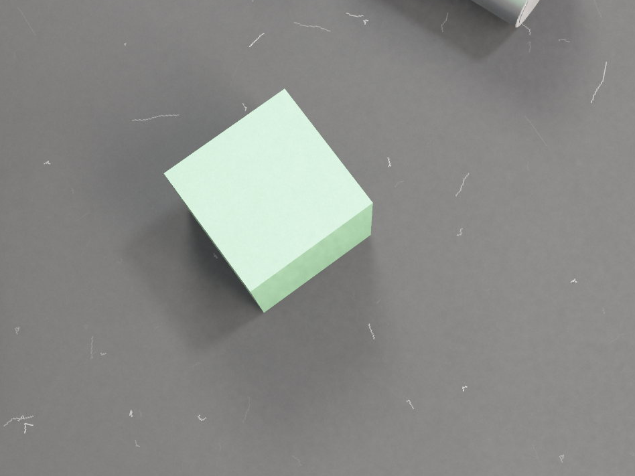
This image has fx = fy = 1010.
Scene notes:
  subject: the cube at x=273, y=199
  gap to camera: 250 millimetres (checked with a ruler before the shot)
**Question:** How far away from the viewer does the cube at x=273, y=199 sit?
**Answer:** 250 millimetres

